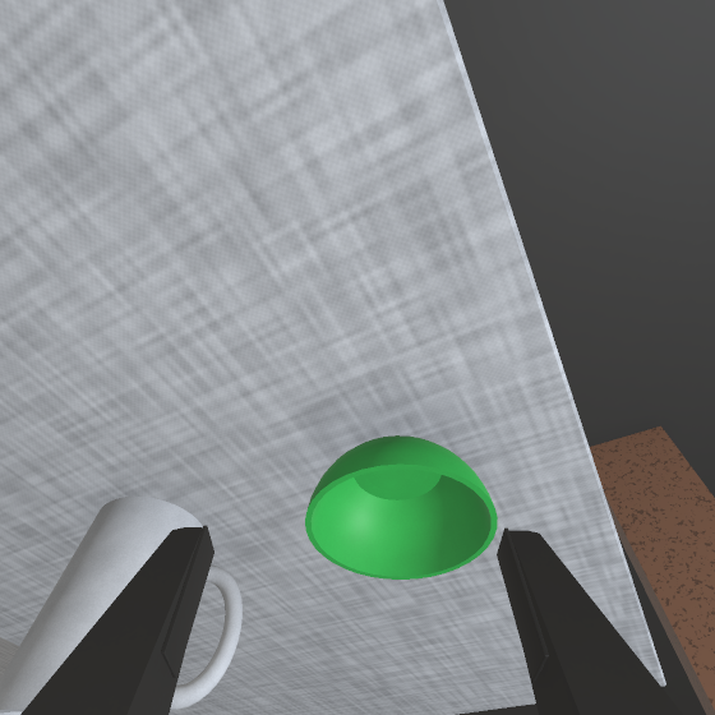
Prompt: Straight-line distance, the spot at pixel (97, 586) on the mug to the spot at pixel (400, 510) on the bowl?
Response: 164 mm.

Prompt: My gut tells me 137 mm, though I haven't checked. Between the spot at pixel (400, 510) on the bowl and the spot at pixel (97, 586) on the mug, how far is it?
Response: 164 mm.

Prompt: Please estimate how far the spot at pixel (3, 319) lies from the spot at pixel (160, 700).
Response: 197 mm.

